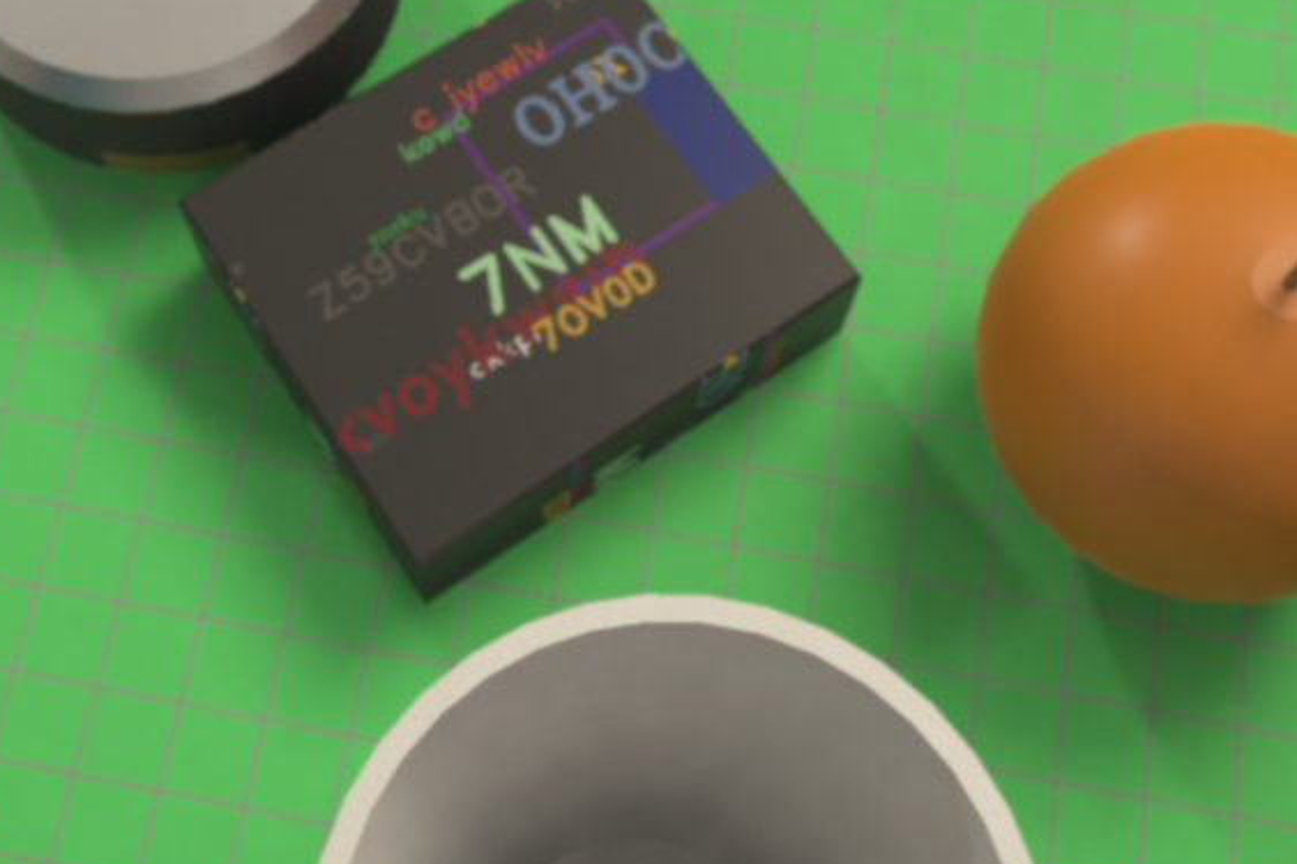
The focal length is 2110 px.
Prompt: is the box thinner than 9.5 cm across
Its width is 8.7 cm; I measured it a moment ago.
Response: Yes.

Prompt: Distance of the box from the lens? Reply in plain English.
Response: That's 34.2 cm.

